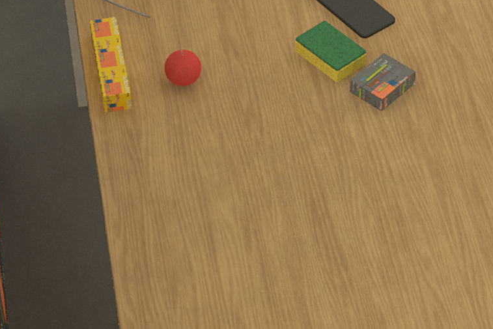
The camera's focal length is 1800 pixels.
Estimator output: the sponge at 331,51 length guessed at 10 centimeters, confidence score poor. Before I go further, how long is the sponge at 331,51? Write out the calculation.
Distance from the camera ≈ 297.2 cm
Edges: (305, 31), (356, 70)
Size in pixels = √((356 - 305)² + (70 - 31)²) = 64 px
Actual size = distance from the camera · size in pixels / focal length = 297.2 · 64 / 1800 = 10.6 cm
